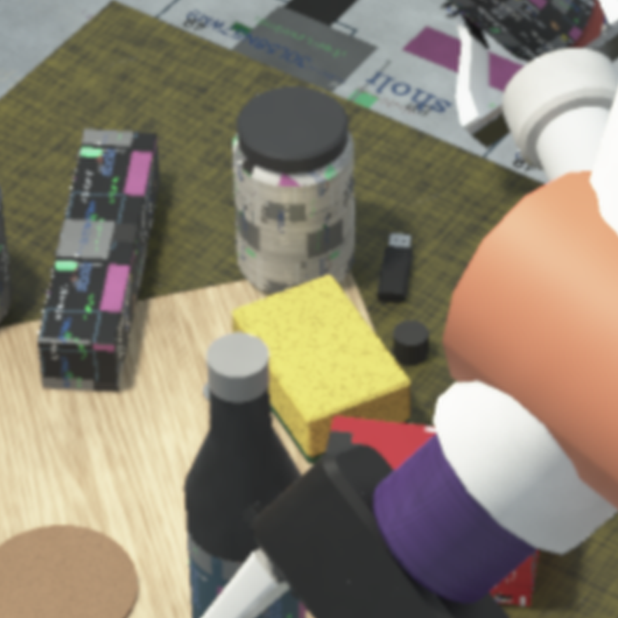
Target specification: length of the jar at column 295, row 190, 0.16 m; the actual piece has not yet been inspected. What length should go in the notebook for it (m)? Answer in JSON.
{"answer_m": 0.12}
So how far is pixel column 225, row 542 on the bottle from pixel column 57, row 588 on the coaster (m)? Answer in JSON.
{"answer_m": 0.18}
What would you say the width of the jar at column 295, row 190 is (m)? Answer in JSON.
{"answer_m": 0.07}
